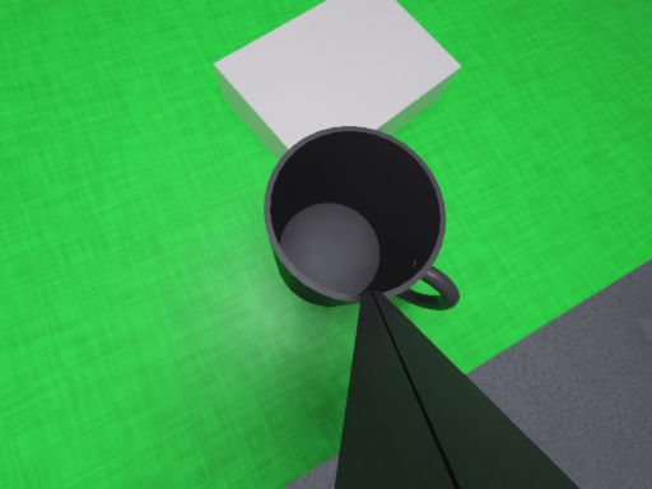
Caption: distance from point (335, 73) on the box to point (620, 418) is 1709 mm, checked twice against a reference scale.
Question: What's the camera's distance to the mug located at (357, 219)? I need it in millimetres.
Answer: 251 mm.

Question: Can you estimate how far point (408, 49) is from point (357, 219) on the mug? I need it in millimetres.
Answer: 155 mm.

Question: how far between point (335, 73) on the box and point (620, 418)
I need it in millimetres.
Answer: 1709 mm.

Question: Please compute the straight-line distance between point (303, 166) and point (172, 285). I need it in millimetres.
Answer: 142 mm.

